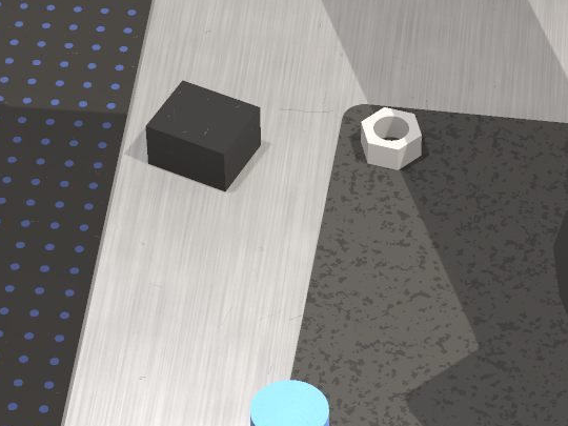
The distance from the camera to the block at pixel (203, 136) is 1225 millimeters.
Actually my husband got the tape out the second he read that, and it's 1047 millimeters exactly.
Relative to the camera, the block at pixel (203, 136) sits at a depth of 1047 millimeters.
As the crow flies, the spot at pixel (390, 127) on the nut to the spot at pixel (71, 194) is 931 millimeters.
